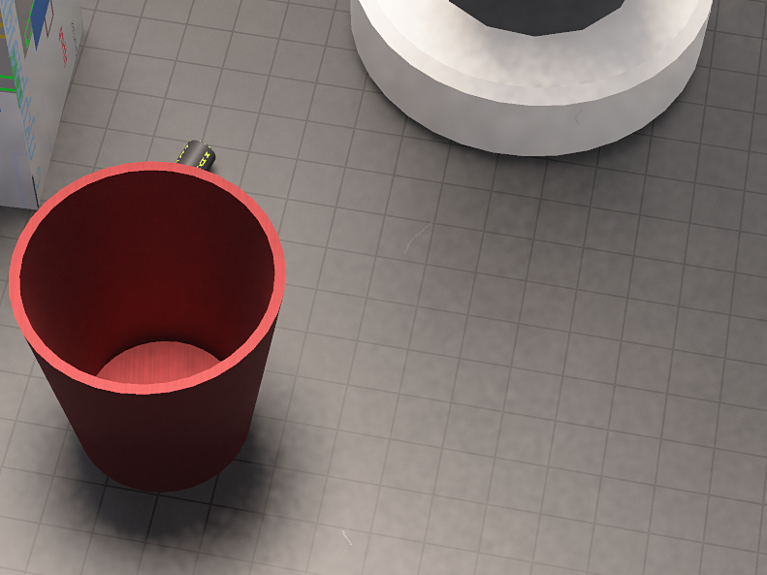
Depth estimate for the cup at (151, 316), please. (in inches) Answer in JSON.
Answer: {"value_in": 26.5}
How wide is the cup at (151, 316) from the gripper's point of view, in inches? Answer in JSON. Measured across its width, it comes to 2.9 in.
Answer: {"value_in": 2.9}
